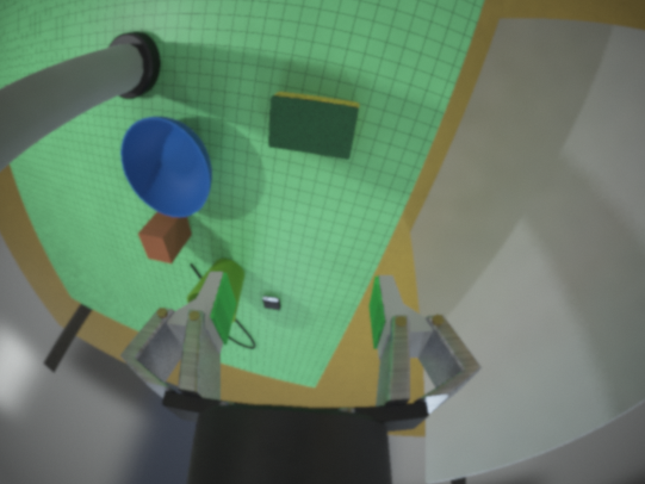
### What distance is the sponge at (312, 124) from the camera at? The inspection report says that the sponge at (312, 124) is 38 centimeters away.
38 centimeters from the camera.

